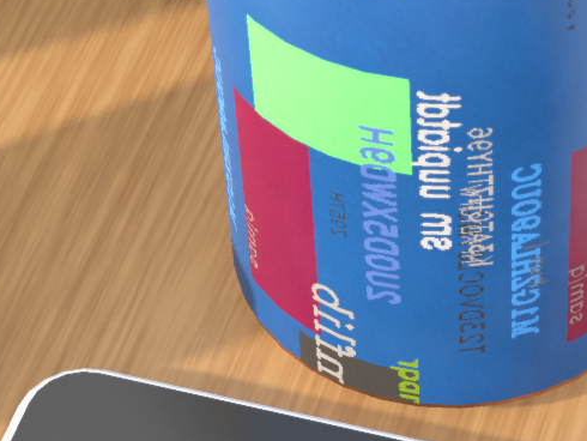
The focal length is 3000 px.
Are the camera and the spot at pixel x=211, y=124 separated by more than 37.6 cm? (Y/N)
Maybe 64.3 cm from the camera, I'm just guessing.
Y

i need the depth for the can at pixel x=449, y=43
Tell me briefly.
Around 41.5 cm.

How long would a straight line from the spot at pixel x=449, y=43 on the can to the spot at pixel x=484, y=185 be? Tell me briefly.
About 3 cm.

